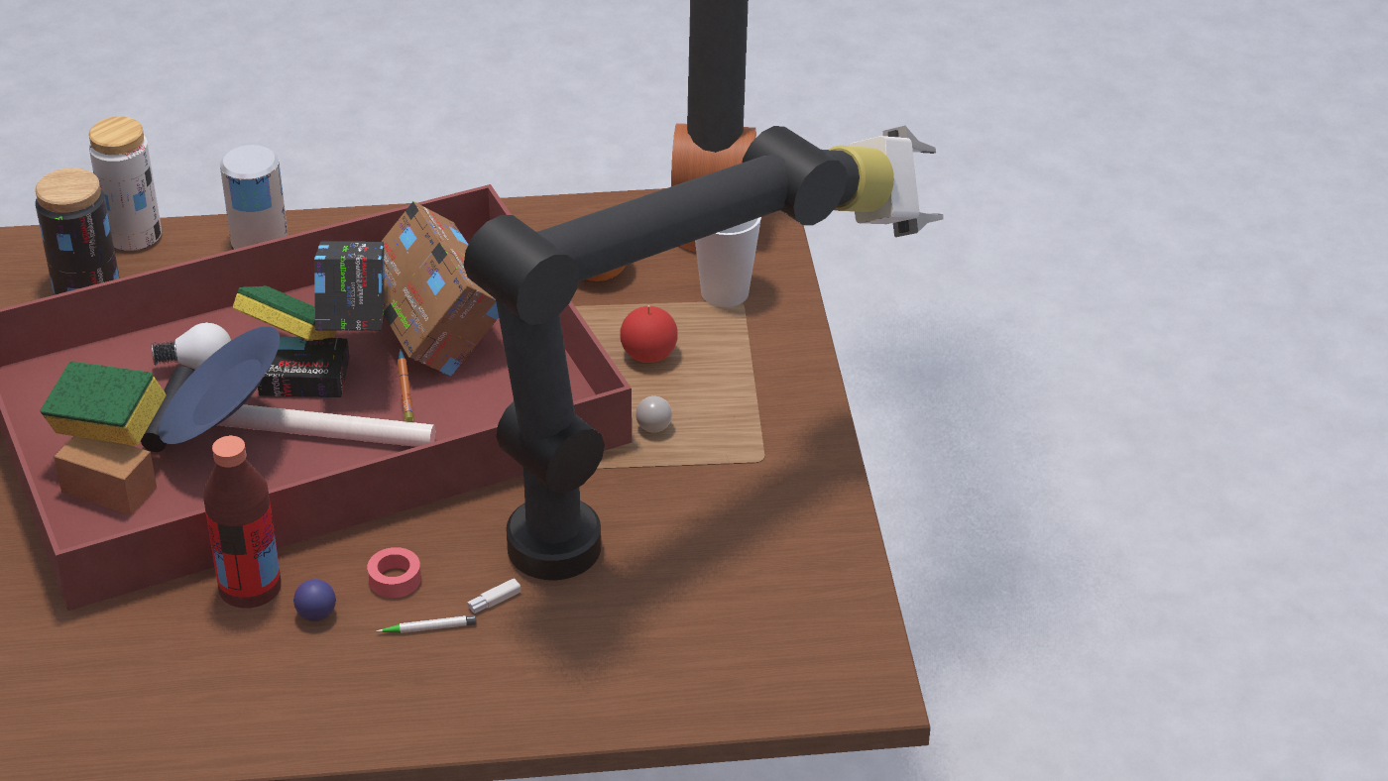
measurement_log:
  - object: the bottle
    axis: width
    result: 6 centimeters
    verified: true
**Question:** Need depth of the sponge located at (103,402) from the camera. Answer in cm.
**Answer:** 241 centimeters.

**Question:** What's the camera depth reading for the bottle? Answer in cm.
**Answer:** 226 centimeters.

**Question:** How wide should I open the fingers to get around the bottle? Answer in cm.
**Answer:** 6 centimeters.

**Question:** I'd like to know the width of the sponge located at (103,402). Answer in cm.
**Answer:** 8 centimeters.

